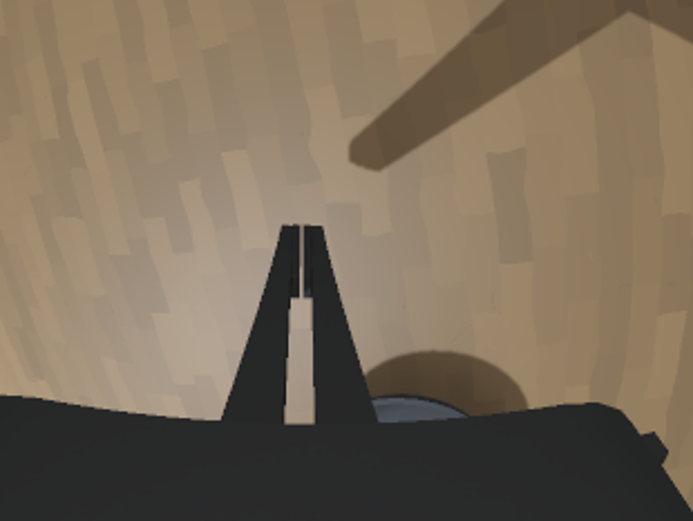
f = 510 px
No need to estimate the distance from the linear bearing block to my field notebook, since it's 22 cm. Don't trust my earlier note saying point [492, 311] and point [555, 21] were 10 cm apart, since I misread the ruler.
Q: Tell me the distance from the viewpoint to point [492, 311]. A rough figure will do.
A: 20 cm
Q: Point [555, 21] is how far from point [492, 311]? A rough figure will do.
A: 11 cm
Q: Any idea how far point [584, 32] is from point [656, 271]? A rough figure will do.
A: 9 cm
